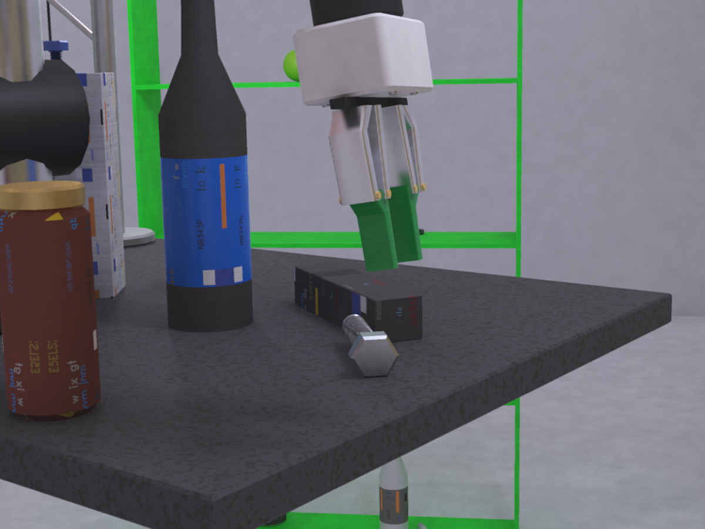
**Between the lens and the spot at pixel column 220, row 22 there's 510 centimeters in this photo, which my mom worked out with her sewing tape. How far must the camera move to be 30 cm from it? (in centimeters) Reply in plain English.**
Going by the figure you gave, it's 480 cm.

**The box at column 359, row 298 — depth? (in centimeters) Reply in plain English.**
The depth of the box at column 359, row 298 is 108.2 cm.

